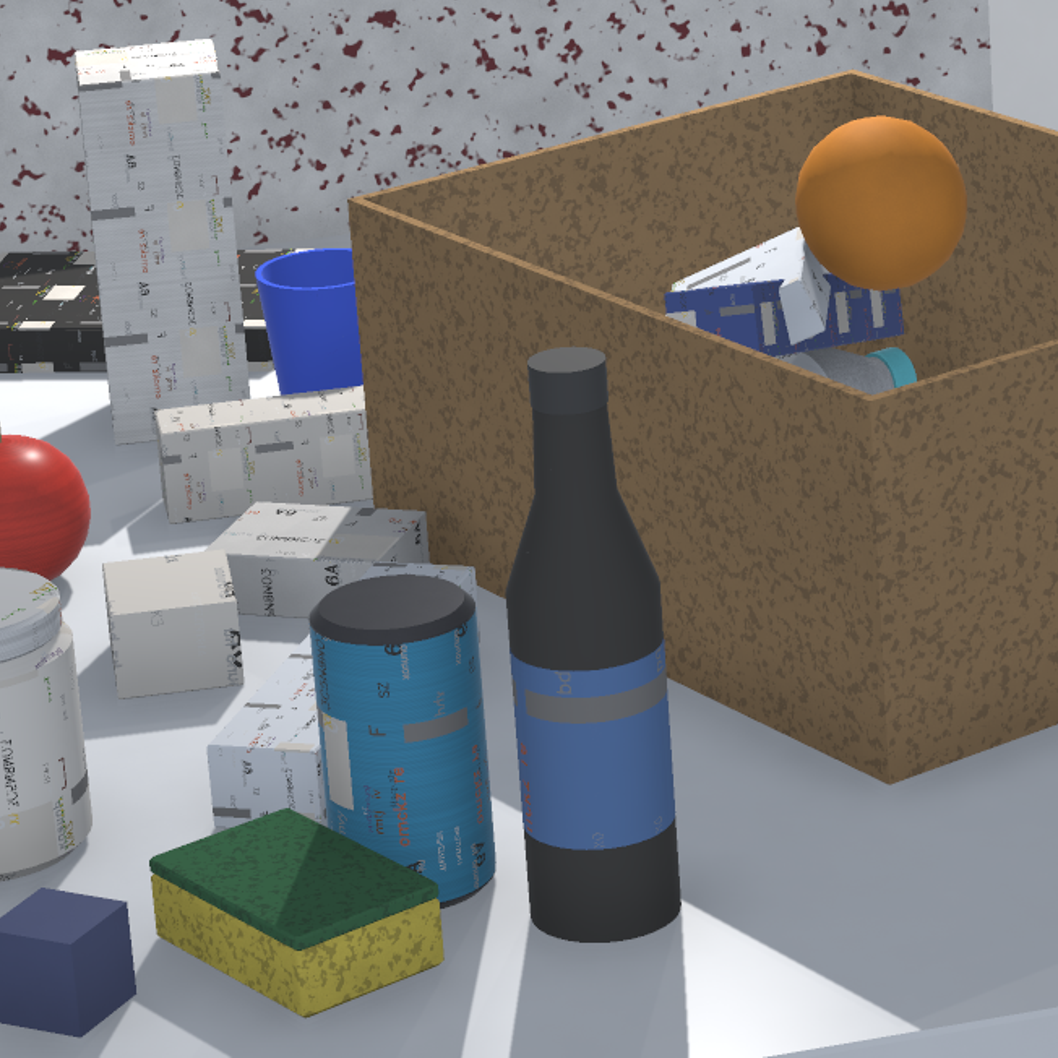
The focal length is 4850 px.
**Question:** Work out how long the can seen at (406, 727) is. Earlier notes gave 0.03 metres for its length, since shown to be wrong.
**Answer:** 0.12 metres

